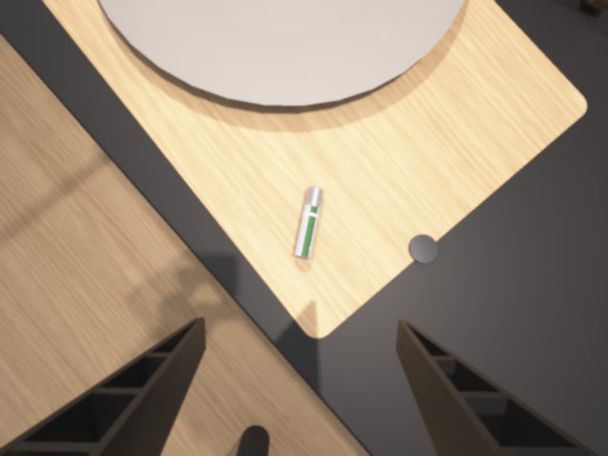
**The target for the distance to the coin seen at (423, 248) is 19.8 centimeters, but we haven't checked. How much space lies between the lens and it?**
~21.1 centimeters

